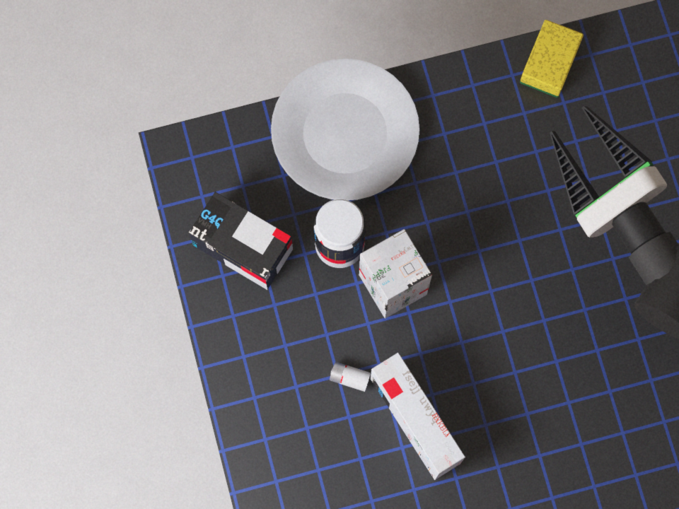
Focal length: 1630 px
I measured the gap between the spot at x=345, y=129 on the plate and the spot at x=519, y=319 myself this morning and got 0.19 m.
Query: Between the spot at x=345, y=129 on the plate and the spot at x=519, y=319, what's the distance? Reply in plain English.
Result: The distance from the spot at x=345, y=129 on the plate to the spot at x=519, y=319 is 0.19 m.
